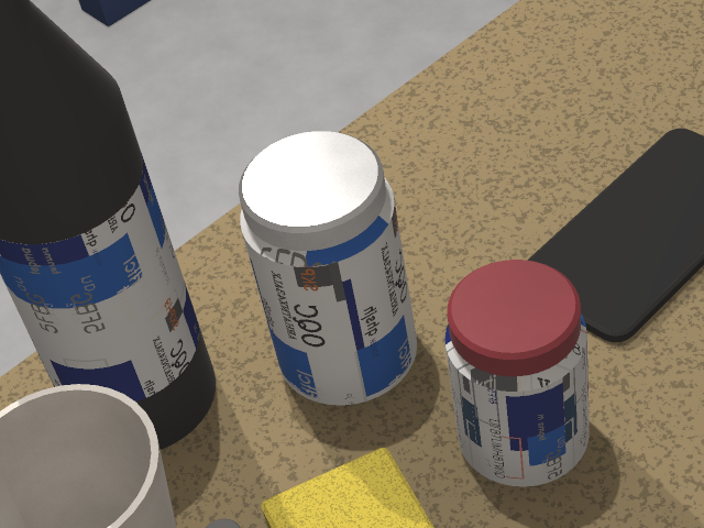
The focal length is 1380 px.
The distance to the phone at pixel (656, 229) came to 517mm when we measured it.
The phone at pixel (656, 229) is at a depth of 517mm.
